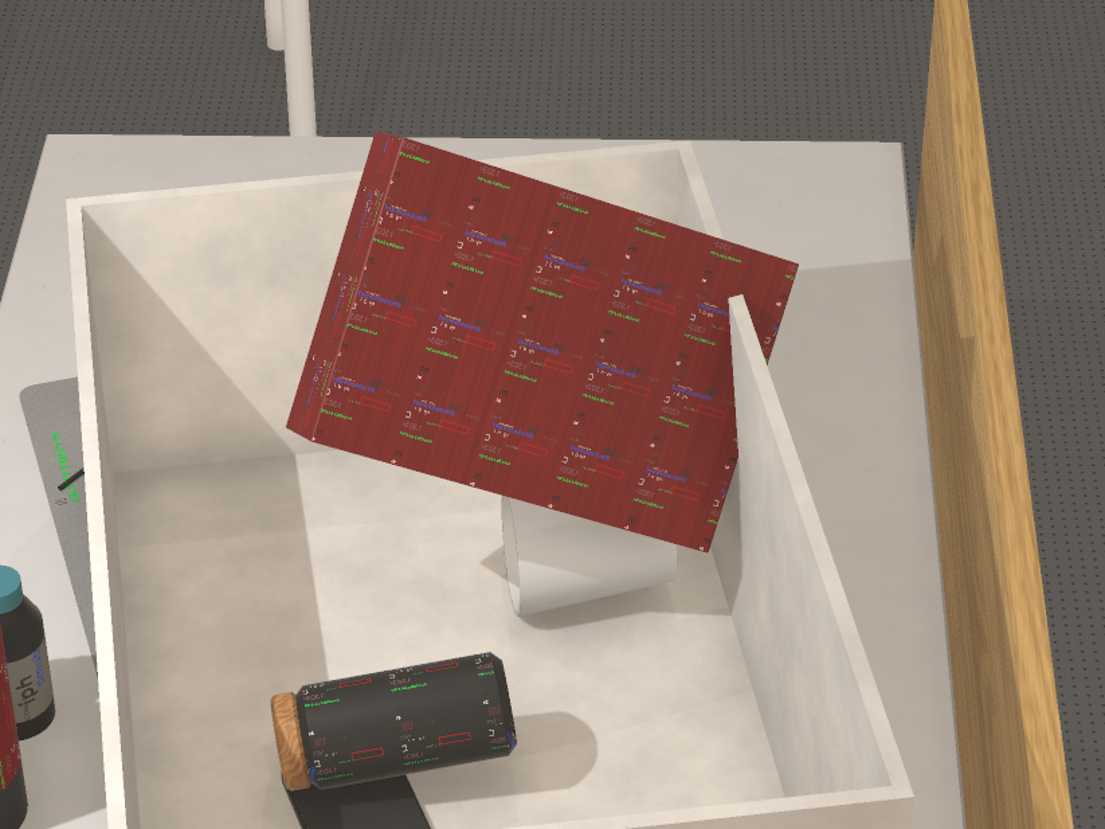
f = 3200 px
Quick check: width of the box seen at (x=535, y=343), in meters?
0.18m.
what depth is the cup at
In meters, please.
1.99m.
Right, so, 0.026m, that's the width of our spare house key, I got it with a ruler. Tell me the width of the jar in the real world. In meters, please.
0.06m.
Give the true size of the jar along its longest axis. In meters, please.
0.14m.
